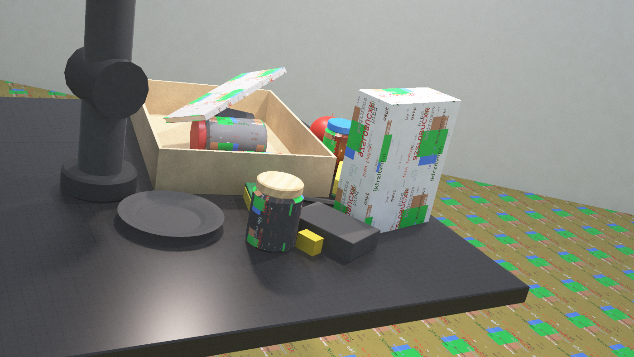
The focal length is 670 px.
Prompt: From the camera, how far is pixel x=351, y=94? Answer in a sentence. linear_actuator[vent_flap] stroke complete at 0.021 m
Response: Seen from the camera, pixel x=351, y=94 lies at a depth of 3.553 m.

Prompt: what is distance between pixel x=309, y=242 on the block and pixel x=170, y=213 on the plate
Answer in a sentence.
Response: A string stretched from pixel x=309, y=242 on the block to pixel x=170, y=213 on the plate would measure 0.212 m.

